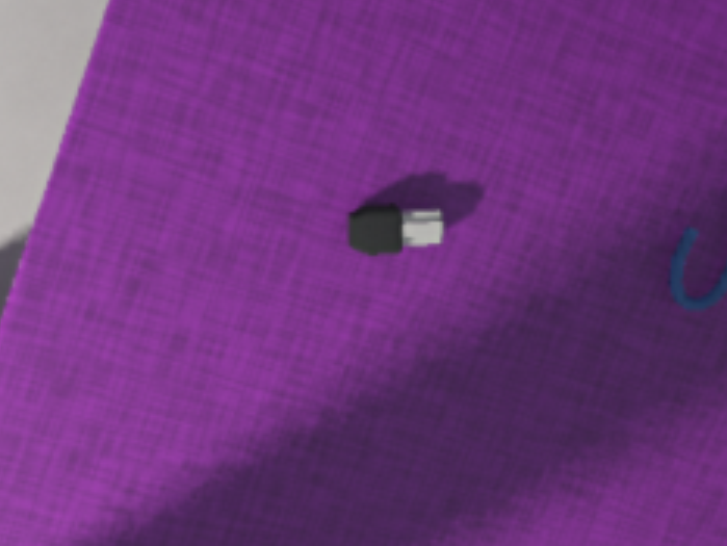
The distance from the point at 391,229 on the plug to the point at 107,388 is 11.5 cm.
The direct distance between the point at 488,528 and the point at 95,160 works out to 20.7 cm.
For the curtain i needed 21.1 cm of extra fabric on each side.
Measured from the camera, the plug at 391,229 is 42 cm away.
